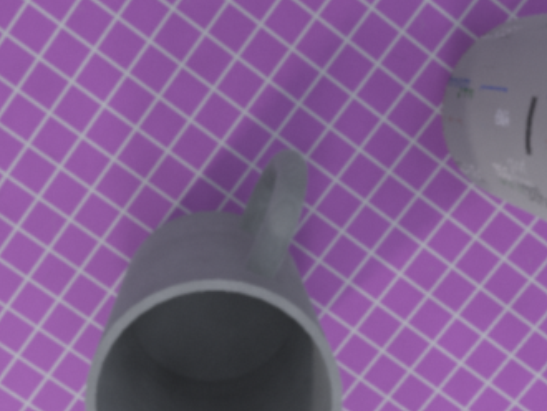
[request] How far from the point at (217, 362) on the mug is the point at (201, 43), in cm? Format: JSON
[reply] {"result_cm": 13.2}
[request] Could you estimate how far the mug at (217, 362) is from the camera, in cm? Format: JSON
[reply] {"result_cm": 29.3}
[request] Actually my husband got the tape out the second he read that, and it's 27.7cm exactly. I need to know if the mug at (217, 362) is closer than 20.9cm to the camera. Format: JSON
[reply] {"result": false}
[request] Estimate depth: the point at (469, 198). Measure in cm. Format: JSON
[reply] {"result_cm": 27.6}
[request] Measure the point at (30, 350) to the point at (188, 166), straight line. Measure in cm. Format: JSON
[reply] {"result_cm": 9.8}
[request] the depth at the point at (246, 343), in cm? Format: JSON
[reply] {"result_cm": 27.6}
